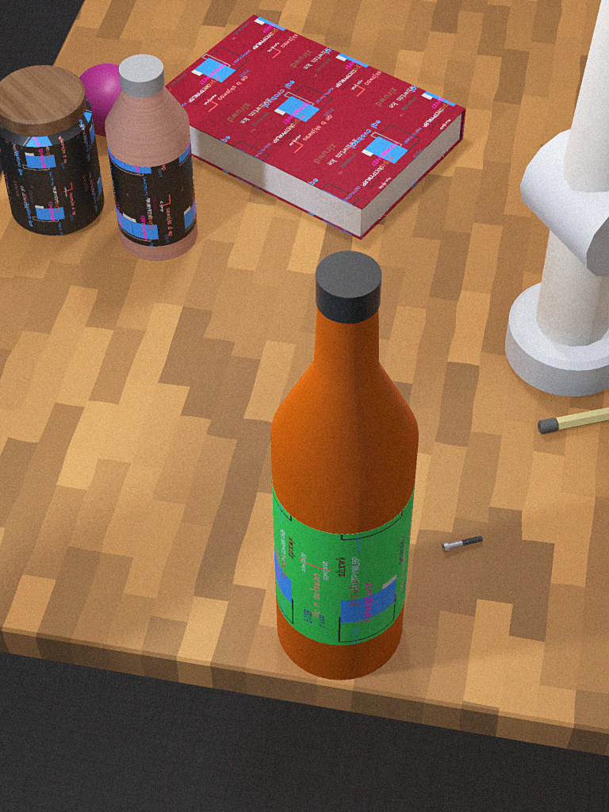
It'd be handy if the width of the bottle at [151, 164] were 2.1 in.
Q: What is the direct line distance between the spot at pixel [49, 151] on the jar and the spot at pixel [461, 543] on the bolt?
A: 15.8 in
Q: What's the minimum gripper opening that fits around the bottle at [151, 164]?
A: 2.3 in
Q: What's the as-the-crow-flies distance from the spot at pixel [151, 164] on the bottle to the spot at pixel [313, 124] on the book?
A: 6.8 in
